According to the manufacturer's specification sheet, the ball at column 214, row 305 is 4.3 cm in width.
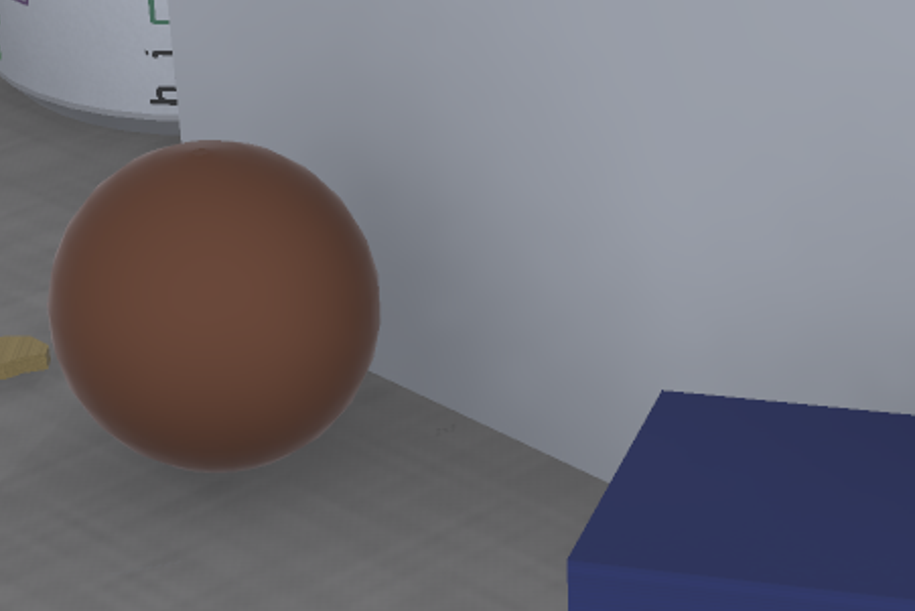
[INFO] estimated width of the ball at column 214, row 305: 4.3 cm
